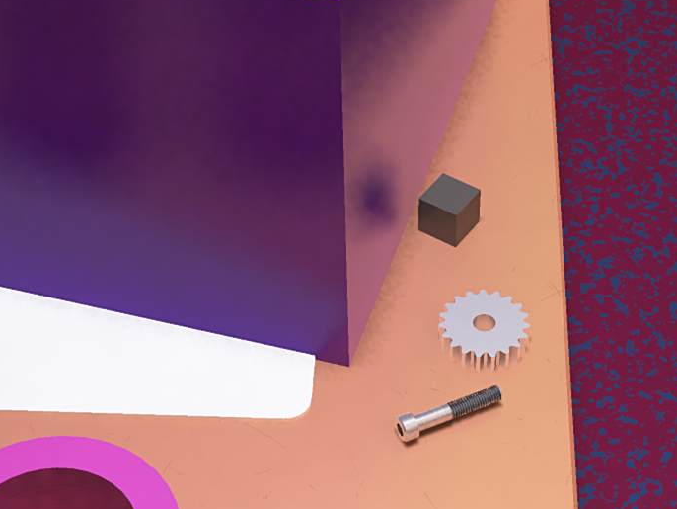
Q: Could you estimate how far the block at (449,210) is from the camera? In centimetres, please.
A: 89.7
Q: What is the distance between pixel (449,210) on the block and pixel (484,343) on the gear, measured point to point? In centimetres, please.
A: 8.2
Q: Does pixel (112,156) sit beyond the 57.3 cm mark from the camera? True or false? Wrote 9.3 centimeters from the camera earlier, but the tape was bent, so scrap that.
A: true
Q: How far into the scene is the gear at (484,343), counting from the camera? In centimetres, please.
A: 85
